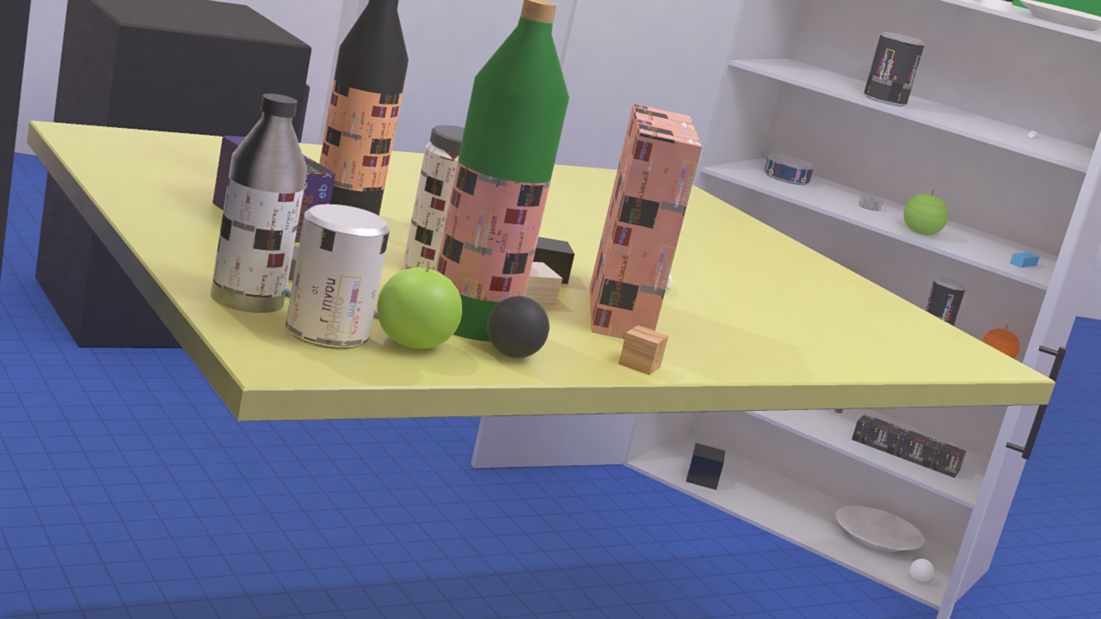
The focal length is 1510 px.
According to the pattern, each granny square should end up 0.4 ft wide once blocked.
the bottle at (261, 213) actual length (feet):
0.6
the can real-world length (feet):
0.4
